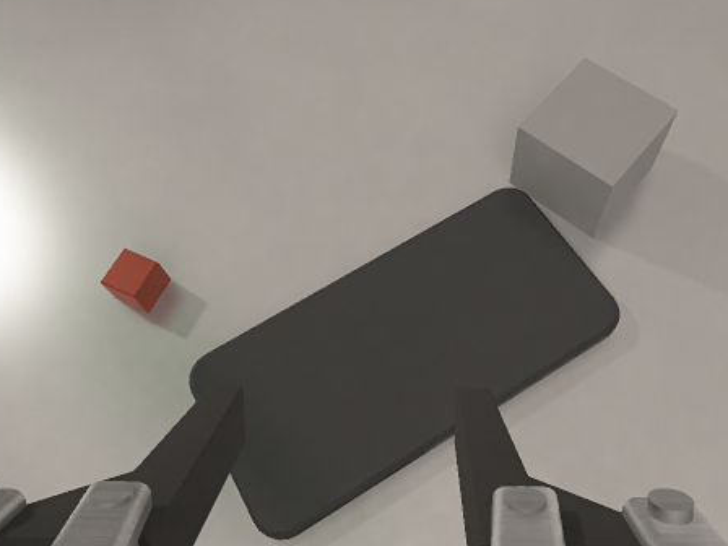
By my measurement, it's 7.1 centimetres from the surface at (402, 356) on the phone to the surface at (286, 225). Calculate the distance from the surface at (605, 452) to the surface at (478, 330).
5.5 centimetres.
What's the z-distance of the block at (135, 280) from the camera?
25.5 centimetres.
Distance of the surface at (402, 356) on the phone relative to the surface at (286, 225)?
7.1 centimetres.
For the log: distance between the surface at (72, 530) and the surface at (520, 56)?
27.8 centimetres.
